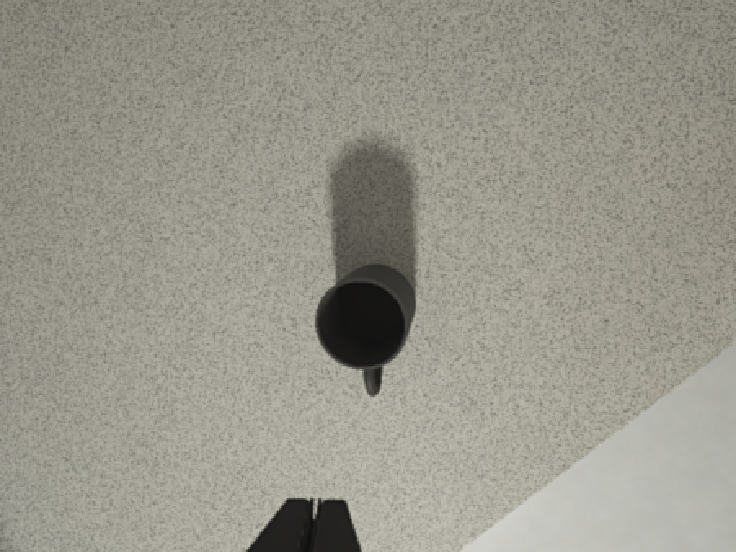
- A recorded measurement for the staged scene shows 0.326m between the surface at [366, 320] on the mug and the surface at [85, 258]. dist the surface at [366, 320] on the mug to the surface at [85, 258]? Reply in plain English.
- I get 0.326m.
